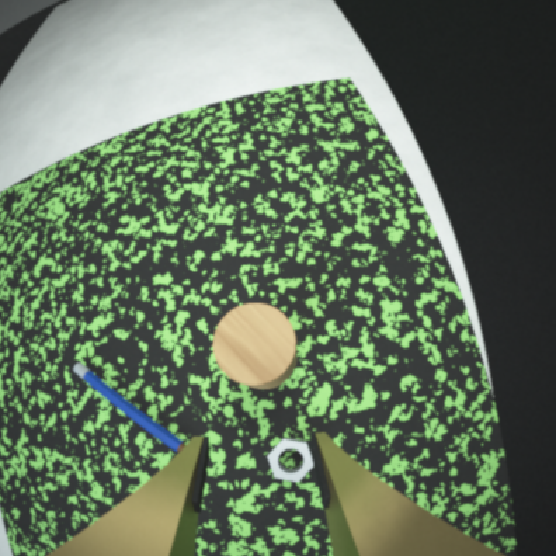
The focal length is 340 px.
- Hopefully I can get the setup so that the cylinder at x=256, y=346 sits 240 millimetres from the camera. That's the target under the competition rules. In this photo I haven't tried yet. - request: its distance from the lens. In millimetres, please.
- Approx. 178 millimetres.
